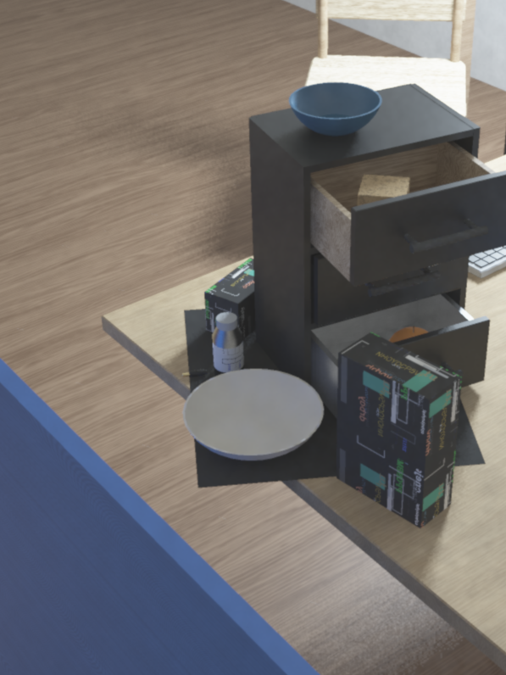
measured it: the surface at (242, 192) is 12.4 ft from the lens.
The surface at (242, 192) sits 12.4 ft from the camera.
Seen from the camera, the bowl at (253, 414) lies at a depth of 5.6 ft.
